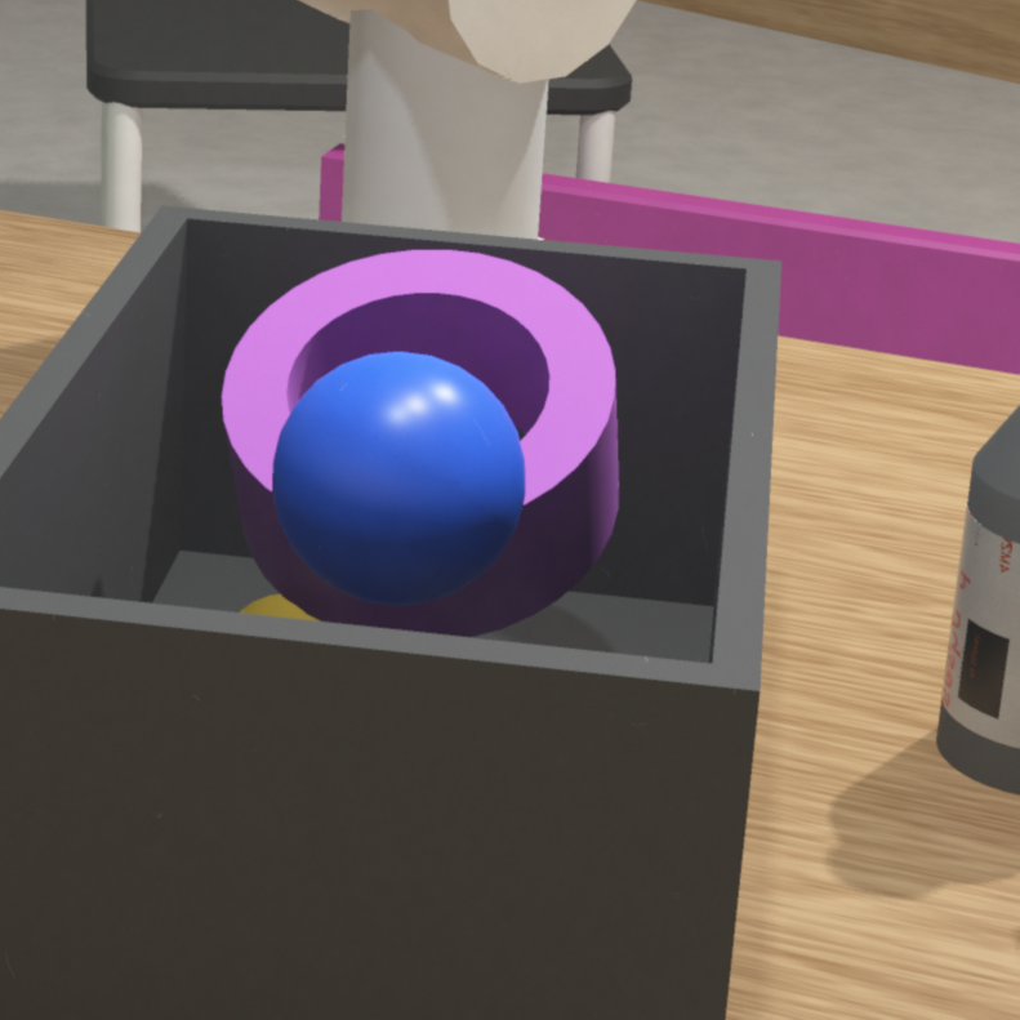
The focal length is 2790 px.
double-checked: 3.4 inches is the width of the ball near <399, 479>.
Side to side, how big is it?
3.4 inches
